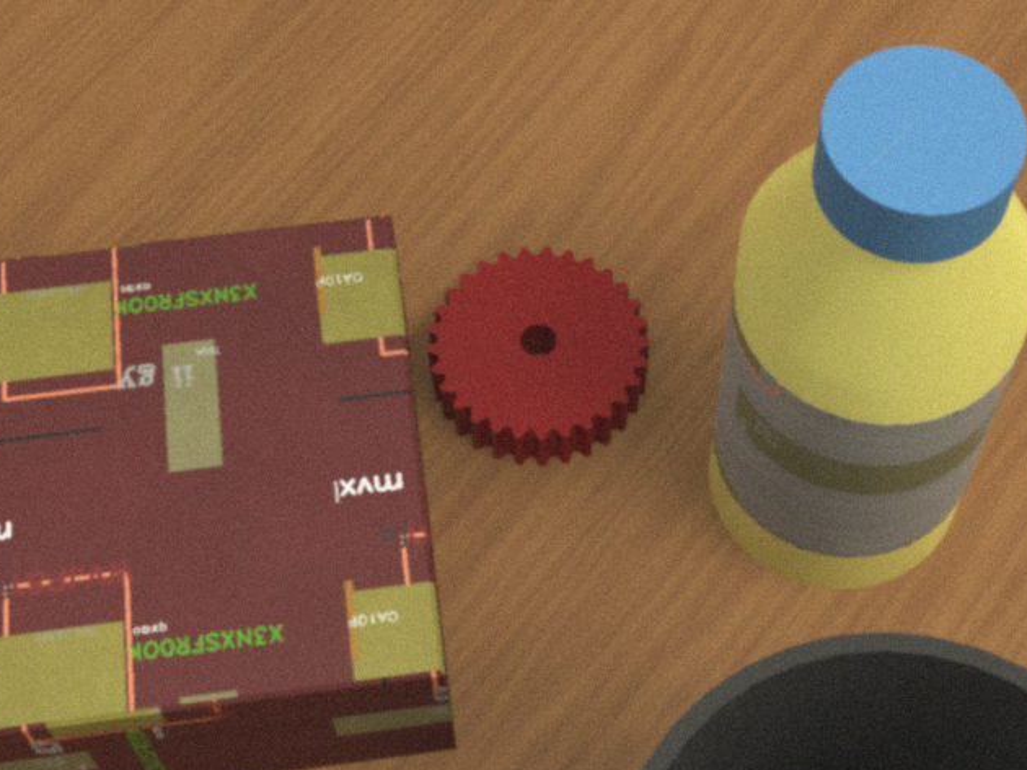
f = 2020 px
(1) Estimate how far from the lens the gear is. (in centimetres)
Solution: about 38.9 centimeters
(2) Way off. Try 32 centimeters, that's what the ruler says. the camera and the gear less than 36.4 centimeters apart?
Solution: yes
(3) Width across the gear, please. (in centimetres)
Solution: about 3.5 centimeters
